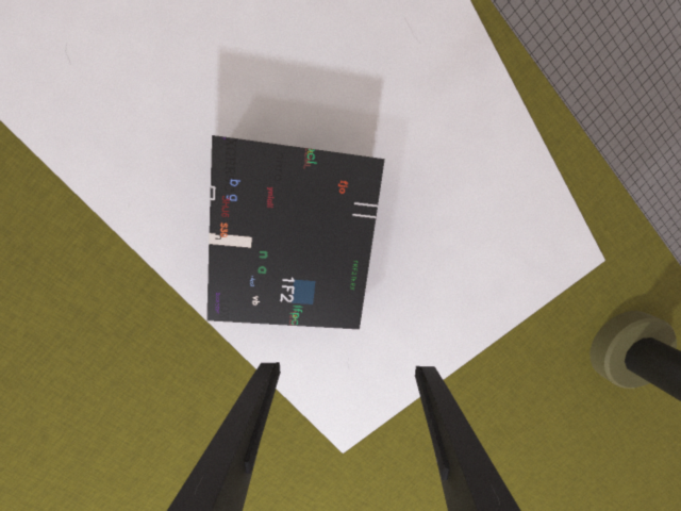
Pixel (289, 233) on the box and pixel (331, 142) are 4 inches apart.
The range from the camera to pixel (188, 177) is 11 inches.
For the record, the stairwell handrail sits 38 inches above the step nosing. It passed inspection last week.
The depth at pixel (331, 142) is 11 inches.
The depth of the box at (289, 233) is 10 inches.
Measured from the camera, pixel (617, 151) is 46 inches away.
